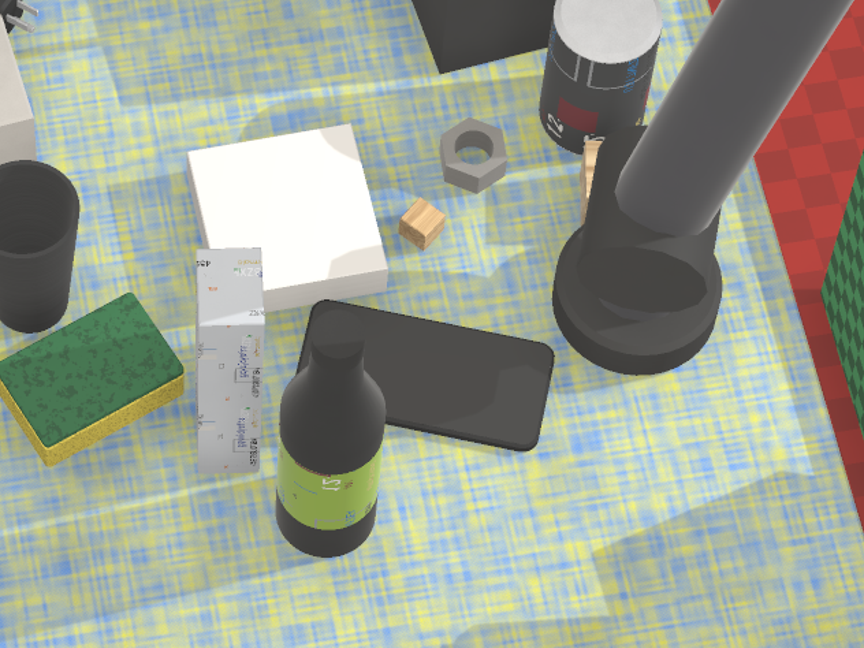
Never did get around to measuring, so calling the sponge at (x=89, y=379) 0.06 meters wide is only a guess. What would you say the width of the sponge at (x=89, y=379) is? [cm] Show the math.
Distance ≈ 230.8 cm
Edges: (62, 328), (118, 430)
Size in pixels = √((118 − 62)² + (430 − 328)²) = 116 px
Focal length ≈ 3830 px
True size = distance × size in pixels / focal length = 230.8 × 116 / 3830 = 7.0 cm
